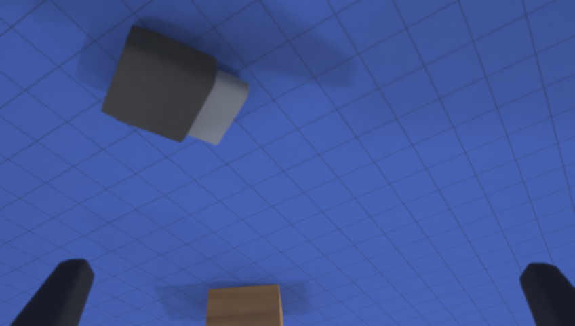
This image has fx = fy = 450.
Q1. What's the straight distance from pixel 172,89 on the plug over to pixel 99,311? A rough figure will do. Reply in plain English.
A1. Roughly 16 cm in a straight line.

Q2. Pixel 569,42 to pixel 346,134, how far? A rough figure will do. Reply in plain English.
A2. My estimate is 7 cm.

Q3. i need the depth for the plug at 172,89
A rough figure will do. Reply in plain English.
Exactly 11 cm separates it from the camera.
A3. The depth is 11 cm.

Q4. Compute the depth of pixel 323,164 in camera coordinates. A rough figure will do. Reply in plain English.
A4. The depth is 15 cm.

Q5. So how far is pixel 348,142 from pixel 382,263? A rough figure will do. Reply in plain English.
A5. 8 cm

